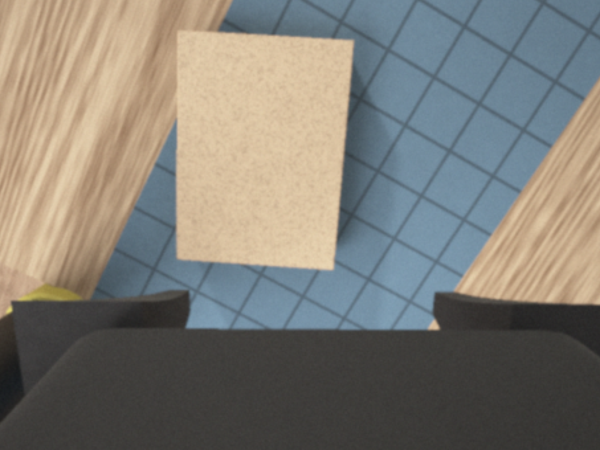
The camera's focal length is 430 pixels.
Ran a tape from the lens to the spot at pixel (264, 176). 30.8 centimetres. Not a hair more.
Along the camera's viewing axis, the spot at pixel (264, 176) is 30.8 centimetres out.
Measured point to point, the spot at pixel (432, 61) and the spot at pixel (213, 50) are 16.4 centimetres apart.
